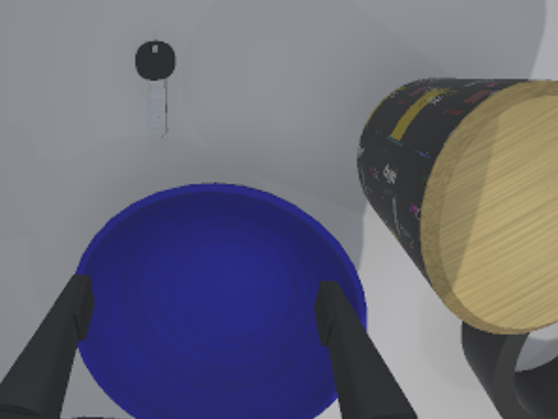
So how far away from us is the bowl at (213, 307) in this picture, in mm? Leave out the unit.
245
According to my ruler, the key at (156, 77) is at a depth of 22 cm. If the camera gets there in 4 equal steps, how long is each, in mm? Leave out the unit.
55
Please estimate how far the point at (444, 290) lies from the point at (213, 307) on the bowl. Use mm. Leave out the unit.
143
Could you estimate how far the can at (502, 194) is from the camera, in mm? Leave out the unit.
125
